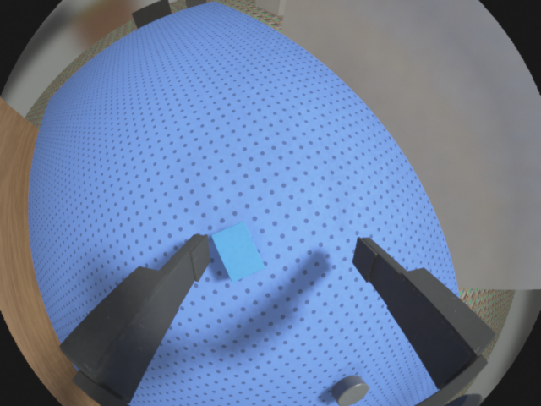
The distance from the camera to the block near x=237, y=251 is 0.124 m.
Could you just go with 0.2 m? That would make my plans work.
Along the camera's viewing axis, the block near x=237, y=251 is 0.124 m out.
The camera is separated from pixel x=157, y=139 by 0.161 m.
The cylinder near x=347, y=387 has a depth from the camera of 0.1 m.
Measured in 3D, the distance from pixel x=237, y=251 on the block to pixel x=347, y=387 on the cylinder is 0.183 m.
